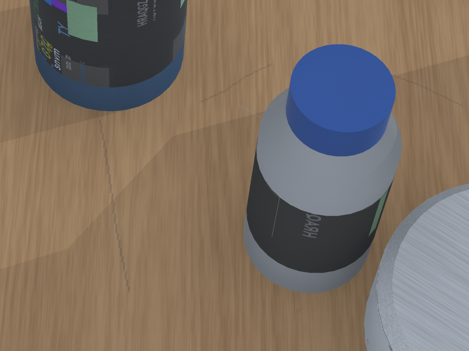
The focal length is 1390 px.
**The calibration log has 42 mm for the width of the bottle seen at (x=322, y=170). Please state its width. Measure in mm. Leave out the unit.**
42

